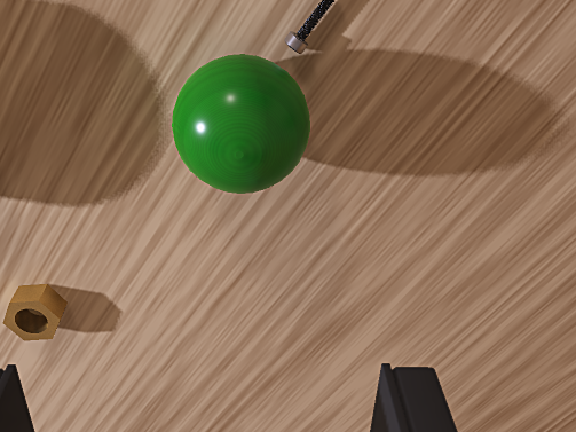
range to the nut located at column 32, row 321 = 0.372 metres
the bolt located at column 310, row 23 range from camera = 0.281 metres
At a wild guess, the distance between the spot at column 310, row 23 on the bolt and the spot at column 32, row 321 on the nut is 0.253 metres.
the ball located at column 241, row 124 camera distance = 0.246 metres
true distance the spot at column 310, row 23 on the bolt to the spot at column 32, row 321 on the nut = 0.259 metres
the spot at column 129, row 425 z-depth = 0.439 metres
